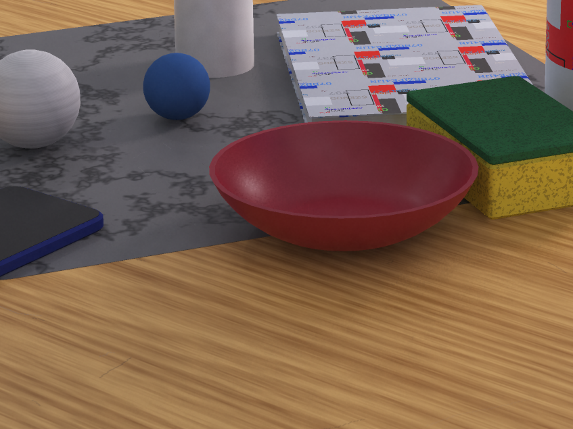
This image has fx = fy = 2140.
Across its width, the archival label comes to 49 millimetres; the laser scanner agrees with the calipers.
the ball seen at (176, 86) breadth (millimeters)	39
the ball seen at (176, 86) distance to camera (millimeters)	1251
